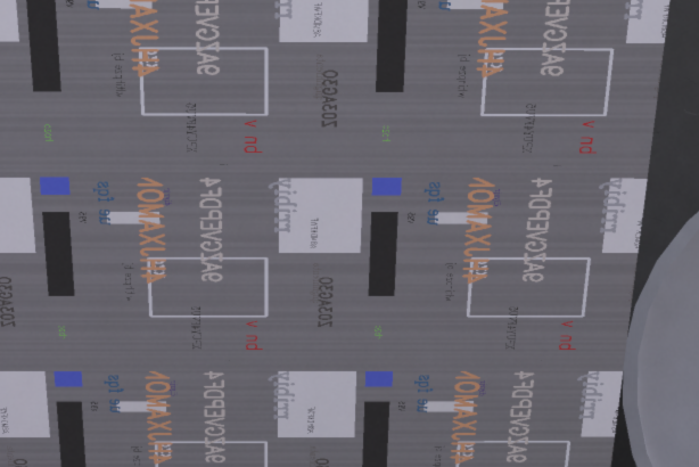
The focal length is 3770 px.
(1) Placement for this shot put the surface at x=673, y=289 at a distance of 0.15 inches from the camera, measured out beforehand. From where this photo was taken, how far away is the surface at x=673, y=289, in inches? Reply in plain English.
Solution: Roughly 31.2 inches. The 0.15 inches figure must have the wrong number or unit.
